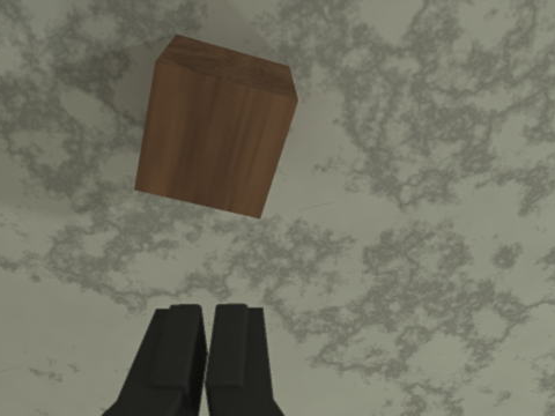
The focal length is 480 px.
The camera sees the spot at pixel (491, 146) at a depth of 23 cm.
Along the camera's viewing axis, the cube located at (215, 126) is 17 cm out.
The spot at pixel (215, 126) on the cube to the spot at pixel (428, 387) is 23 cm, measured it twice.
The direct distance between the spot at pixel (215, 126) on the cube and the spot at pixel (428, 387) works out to 23 cm.
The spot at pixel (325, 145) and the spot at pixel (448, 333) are 14 cm apart.
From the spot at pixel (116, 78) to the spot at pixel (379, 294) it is 17 cm.
